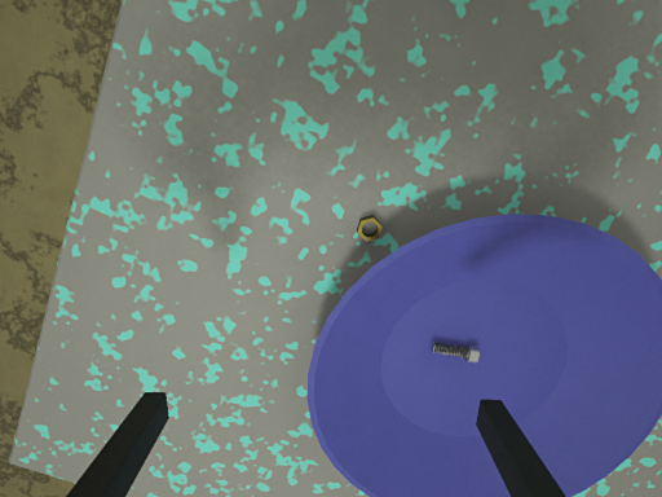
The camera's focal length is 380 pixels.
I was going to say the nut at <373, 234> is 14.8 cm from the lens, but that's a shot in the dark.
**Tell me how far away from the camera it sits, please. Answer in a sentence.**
Along the camera's viewing axis, the nut at <373, 234> is 16.7 cm out.

